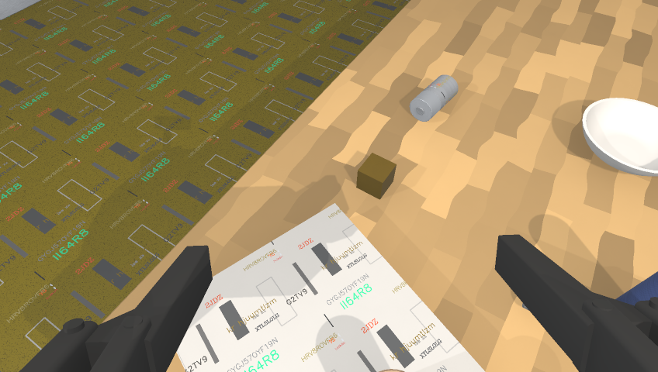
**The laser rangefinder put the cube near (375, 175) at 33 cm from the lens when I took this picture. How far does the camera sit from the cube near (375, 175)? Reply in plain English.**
The depth of the cube near (375, 175) is 33 cm.

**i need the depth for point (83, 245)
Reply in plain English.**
The scene depth at point (83, 245) is 112 cm.

